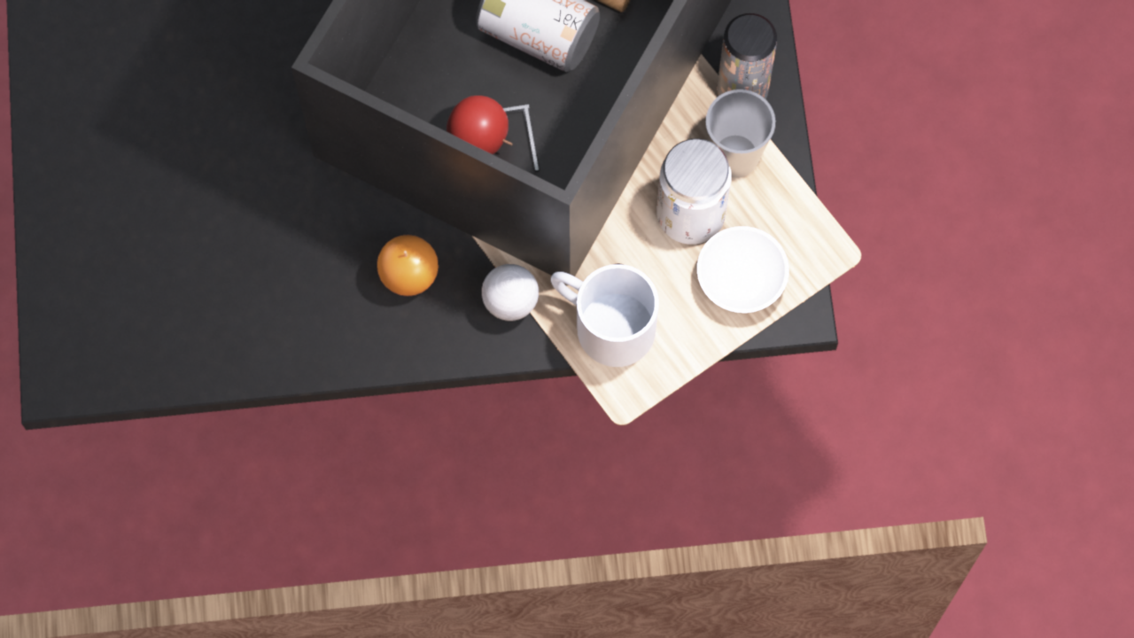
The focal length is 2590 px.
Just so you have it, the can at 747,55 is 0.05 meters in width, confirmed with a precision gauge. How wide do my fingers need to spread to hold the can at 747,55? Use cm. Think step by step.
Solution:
Real span = 5.0 cm (given)
So the width is 5.0 cm.
